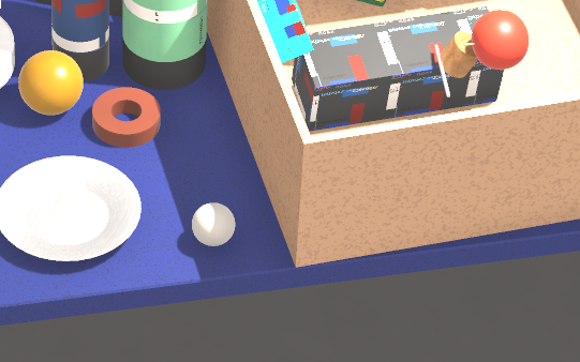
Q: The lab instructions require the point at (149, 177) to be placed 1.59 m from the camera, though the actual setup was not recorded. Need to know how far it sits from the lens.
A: 2.73 m
